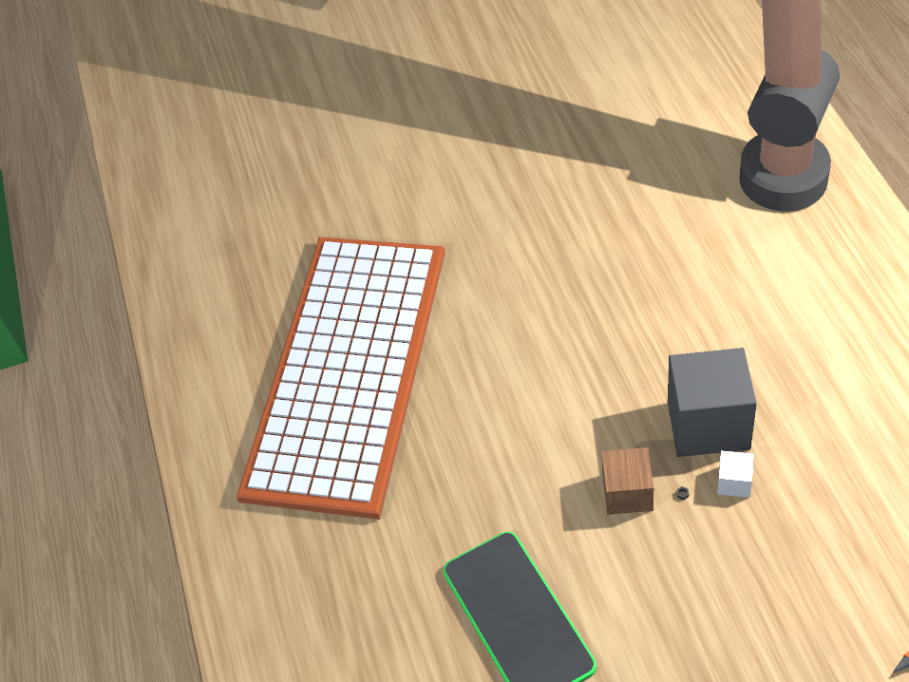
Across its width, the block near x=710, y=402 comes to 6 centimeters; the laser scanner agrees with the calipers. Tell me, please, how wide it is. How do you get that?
Actual size ≈ 6.0 cm (given)
Answer: 6.0 cm
